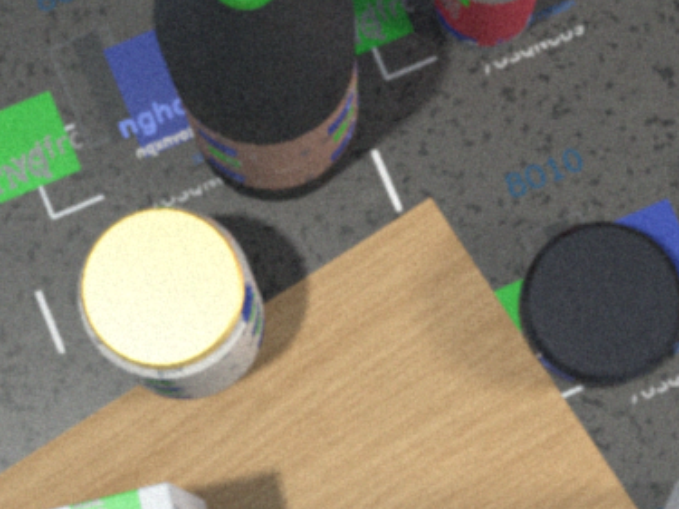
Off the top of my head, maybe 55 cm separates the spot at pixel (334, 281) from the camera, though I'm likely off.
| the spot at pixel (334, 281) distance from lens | 119 cm |
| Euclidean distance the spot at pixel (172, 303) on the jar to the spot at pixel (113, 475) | 17 cm |
